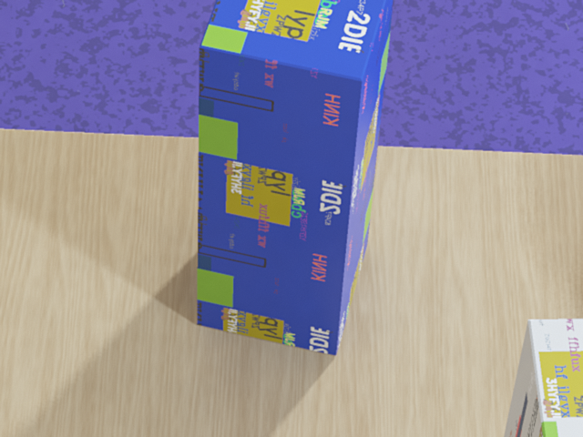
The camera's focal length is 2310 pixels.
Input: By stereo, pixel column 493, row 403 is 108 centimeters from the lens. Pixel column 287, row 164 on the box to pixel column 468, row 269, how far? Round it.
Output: I get 17 centimeters.
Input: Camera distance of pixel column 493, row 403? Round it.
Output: The camera is 108 centimeters from pixel column 493, row 403.
